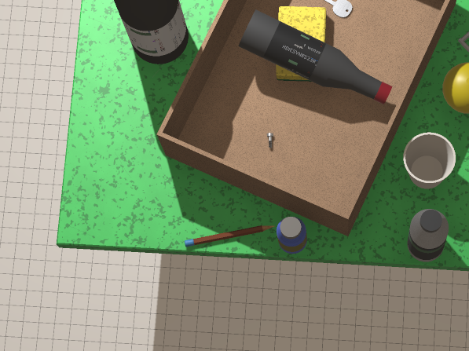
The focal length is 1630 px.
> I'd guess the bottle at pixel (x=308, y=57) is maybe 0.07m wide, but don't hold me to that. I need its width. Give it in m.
0.06m.
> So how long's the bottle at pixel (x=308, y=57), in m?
0.23m.
